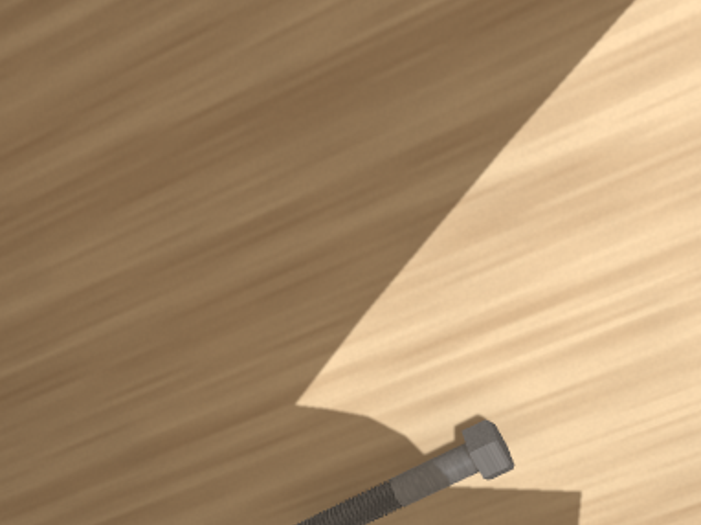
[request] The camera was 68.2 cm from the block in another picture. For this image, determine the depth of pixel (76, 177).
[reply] approximately 16.8 cm
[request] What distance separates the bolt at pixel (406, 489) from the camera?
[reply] approximately 16.3 cm
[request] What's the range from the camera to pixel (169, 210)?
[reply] approximately 16.7 cm
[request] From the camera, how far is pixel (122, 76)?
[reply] approximately 16.3 cm
